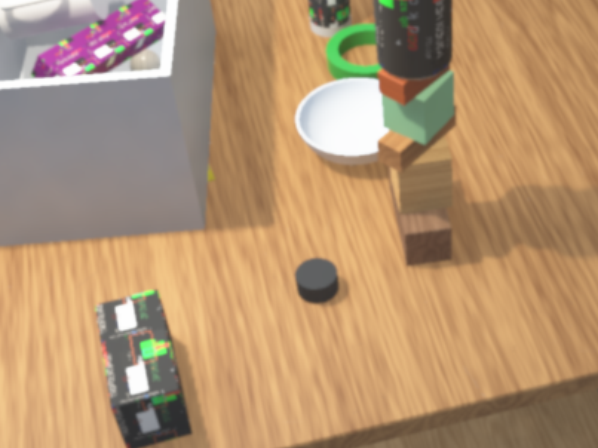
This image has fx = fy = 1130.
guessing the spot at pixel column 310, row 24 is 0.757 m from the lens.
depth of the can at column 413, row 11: 1.018 m
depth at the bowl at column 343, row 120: 1.399 m
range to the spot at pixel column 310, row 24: 1.545 m
